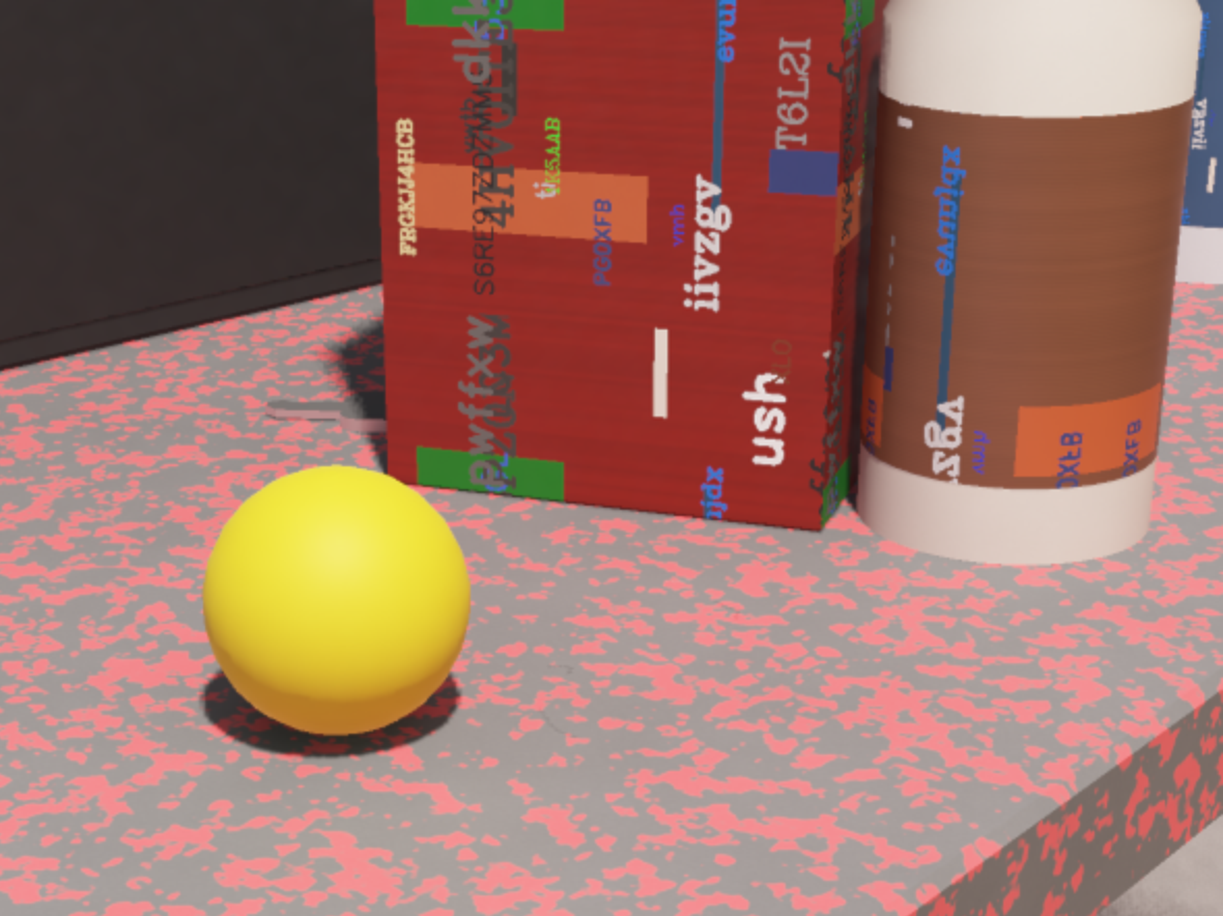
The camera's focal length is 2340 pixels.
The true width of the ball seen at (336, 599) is 4.1 cm.
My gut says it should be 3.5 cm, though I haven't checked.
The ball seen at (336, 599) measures 4.1 cm across.
